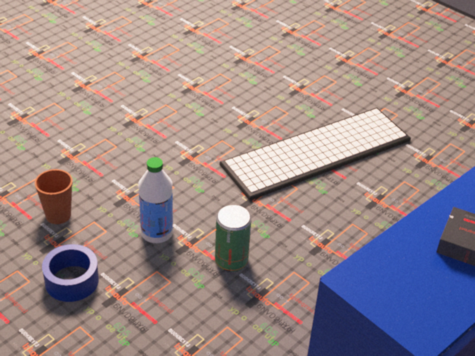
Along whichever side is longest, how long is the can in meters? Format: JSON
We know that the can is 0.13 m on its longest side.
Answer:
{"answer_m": 0.13}
